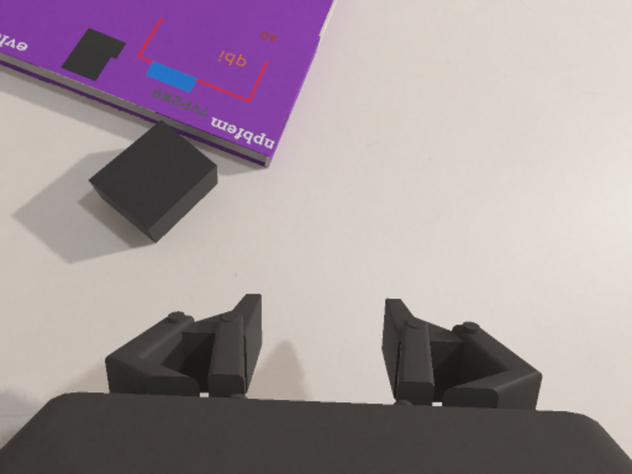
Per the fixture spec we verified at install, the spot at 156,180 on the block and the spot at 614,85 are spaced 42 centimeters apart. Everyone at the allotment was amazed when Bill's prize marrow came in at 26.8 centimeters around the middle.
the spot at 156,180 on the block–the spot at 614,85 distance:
42 centimeters.
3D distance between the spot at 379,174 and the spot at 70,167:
20.9 centimeters.
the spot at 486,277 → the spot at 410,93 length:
15.9 centimeters.
